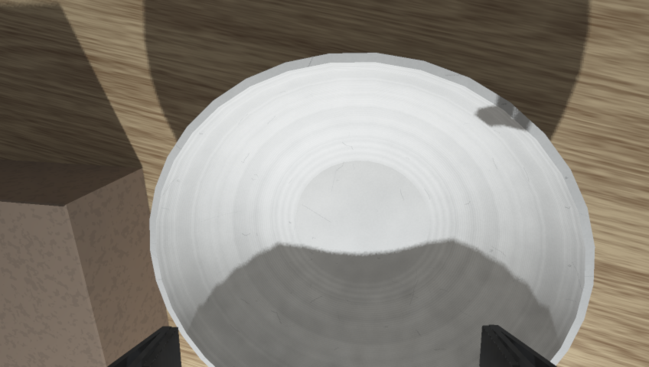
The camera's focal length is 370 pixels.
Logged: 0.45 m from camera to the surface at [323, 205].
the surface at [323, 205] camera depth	0.45 m.
